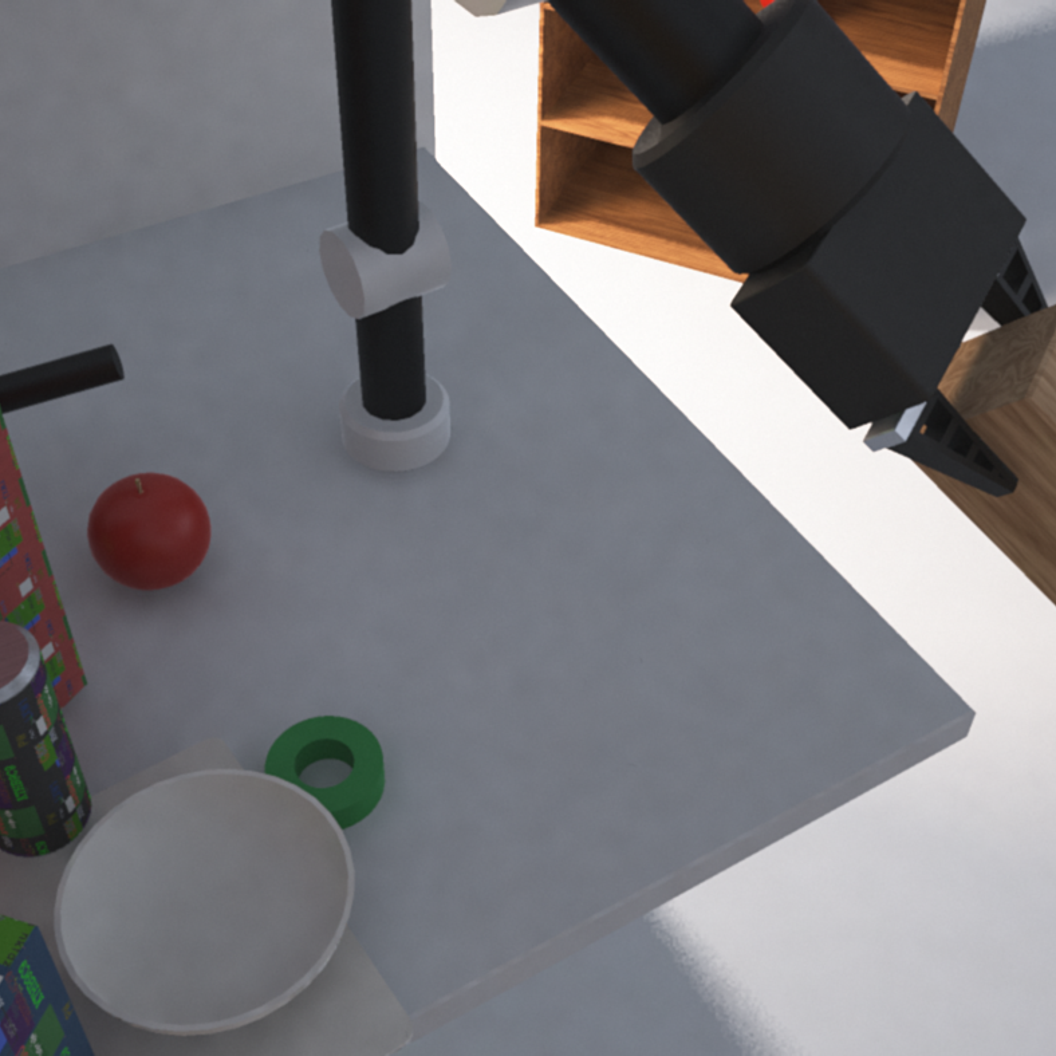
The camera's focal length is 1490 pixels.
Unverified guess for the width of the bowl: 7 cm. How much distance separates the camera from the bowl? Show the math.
Actual size ≈ 13.8 cm
Edge pixels: (101, 1005), (310, 796)
Size in pixels = √((310 - 101)² + (1005 - 796)²) = 296 px
Distance = focal length × actual size / size in pixels = 1490 × 13.8 / 296 = 69.5 cm
